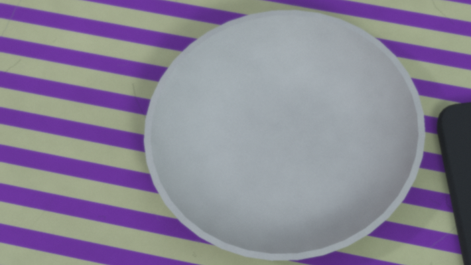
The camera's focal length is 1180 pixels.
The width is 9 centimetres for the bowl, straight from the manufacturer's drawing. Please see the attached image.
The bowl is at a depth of 40 centimetres.
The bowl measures 9 centimetres across.
